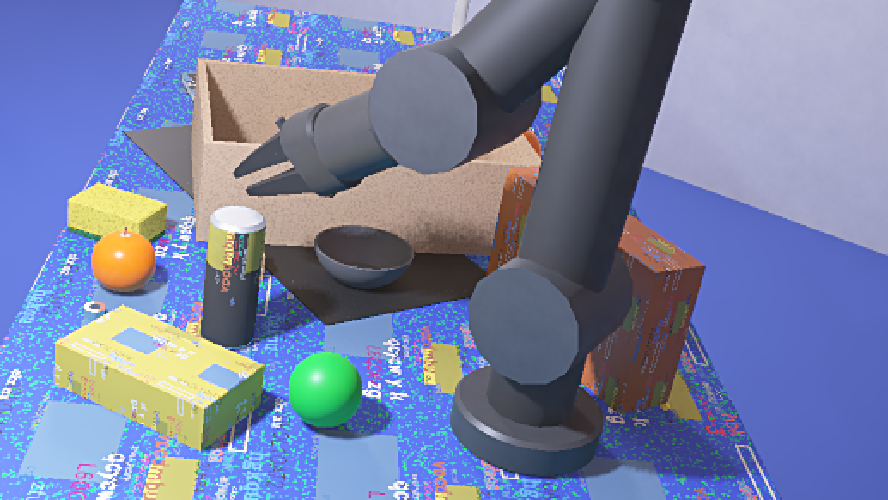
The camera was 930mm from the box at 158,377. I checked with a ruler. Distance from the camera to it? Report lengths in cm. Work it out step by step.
Distance = 93.0 cm (given)
Answer: 93.0 cm
